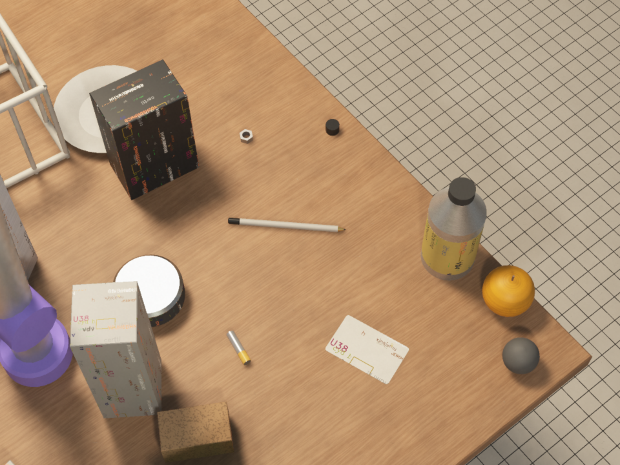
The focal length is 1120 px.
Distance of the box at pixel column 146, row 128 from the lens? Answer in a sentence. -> The camera is 4.4 ft from the box at pixel column 146, row 128.
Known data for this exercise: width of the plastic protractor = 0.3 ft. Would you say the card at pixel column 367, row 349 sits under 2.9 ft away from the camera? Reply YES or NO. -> NO.
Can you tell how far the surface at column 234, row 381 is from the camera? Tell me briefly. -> Close to 4.3 ft.
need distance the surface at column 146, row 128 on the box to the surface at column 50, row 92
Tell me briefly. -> Roughly 0.8 ft in a straight line.
